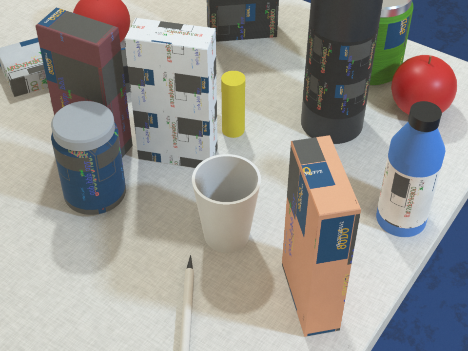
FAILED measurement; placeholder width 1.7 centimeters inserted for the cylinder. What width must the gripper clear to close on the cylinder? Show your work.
Distance from the camera ≈ 94.7 cm
Edges: (222, 104), (244, 104)
Size in the image = 244 - 222 = 22 px
Focal length ≈ 820 px
Physical size = distance from the camera * size in the image / focal length = 94.7 * 22 / 820 = 2.5 cm
